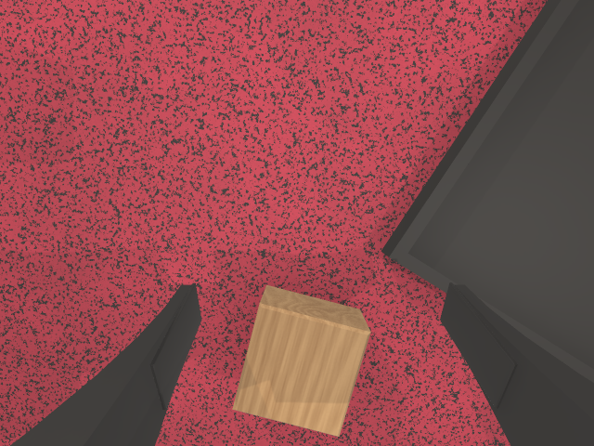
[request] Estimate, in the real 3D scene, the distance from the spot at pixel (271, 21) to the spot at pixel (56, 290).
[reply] About 16.2 centimeters.
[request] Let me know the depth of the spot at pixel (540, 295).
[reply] I'd estimate 13.7 centimeters.
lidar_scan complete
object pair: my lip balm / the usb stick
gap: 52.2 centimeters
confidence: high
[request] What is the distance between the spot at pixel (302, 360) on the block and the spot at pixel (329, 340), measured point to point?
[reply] ~1.4 centimeters
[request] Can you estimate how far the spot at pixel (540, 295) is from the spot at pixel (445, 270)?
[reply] Looks like 4.6 centimeters.
